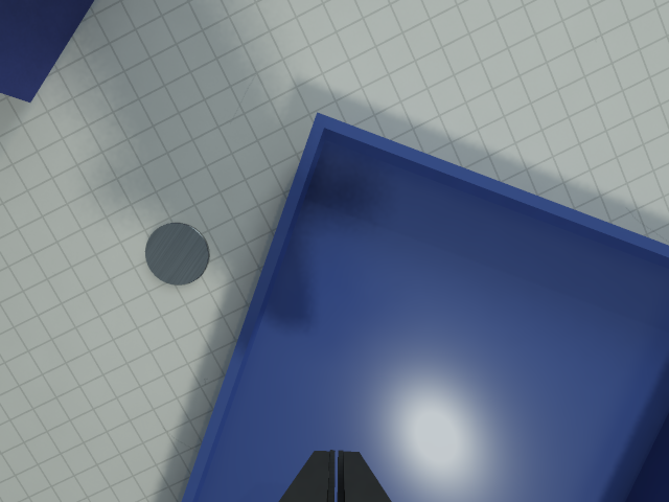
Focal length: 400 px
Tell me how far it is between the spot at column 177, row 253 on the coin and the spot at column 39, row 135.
approximately 0.067 m
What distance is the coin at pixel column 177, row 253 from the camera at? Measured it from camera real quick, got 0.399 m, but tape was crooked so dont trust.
approximately 0.151 m
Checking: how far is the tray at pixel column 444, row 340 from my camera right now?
approximately 0.155 m
